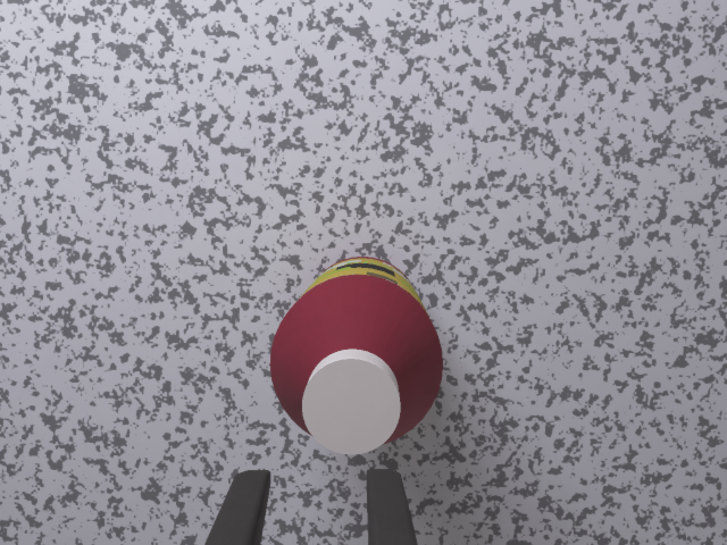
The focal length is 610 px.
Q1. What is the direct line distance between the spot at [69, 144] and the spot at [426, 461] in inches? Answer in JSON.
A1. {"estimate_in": 10.9}

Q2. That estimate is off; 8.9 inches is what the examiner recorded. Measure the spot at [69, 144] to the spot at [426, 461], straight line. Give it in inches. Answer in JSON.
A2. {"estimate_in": 8.9}

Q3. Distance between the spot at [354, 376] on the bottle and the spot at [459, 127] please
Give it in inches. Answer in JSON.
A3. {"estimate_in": 6.5}

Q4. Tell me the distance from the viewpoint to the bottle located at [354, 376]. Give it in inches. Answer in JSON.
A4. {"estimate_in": 5.9}

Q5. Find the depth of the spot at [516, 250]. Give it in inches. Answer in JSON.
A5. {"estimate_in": 11.2}

